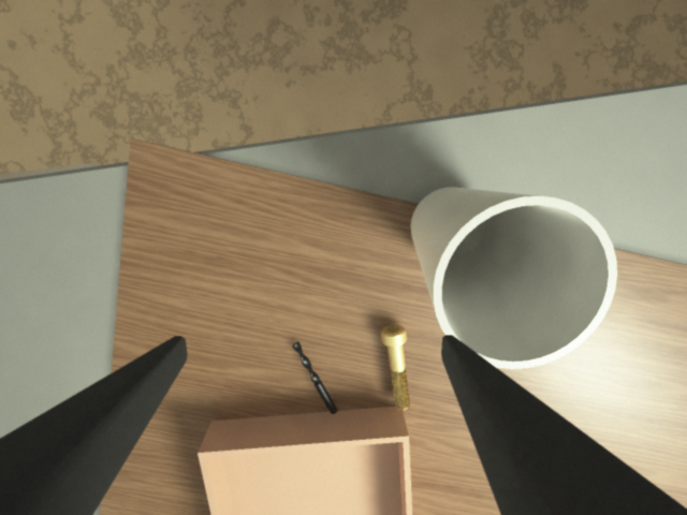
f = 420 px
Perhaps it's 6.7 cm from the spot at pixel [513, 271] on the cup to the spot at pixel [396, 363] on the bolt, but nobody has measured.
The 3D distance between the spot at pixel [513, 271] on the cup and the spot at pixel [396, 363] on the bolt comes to 9.5 cm.
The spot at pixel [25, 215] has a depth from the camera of 24.7 cm.
